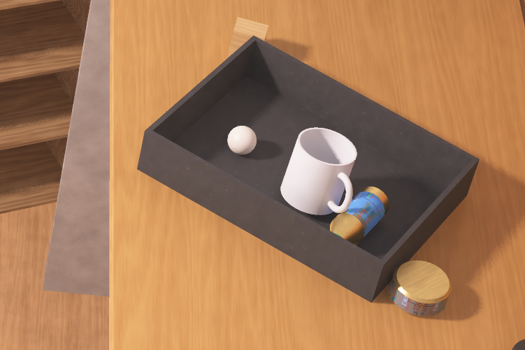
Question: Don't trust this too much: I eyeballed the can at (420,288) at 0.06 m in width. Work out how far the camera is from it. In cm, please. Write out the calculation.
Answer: True span ~ 8.4 cm
Endpoints: (391, 278), (448, 297)
Span in pixels = sqrt((448 - 391)**2 + (297 - 278)**2) = 60 px
Focal length ~ 2190 px
Depth = focal length * true span / span in pixels = 2190 * 8.4 / 60 = 306.6 cm
